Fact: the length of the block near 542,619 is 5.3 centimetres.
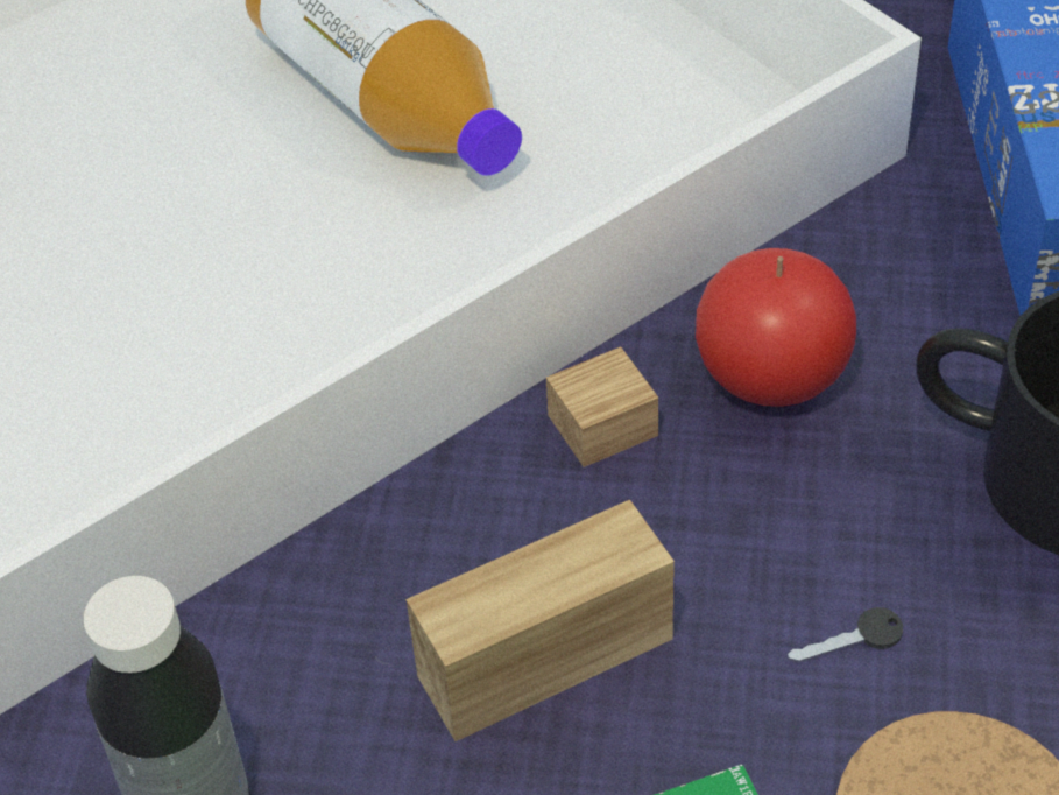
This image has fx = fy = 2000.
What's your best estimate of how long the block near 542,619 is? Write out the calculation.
Physical size ~ 5.3 cm, as given
No estimate is needed, so the answer is 5.3 cm.
